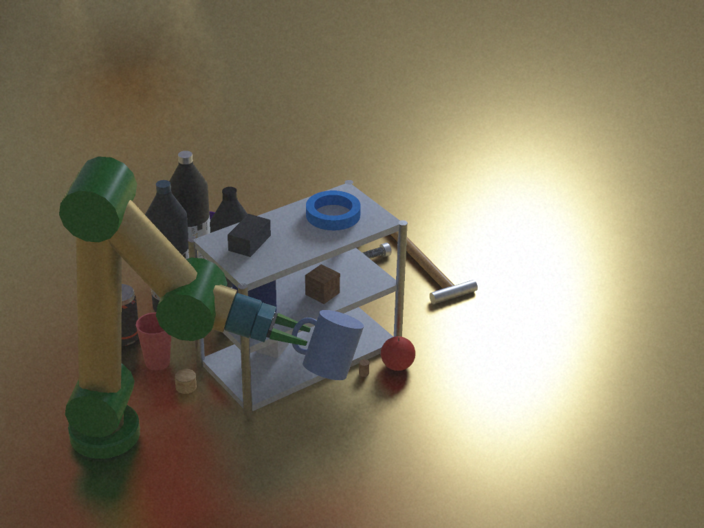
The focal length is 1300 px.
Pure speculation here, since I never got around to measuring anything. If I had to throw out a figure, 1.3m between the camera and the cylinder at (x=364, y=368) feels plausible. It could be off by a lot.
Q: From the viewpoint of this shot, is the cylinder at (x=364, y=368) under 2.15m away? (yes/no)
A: No.
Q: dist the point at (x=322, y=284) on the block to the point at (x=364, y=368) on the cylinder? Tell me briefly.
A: 0.21m or so.
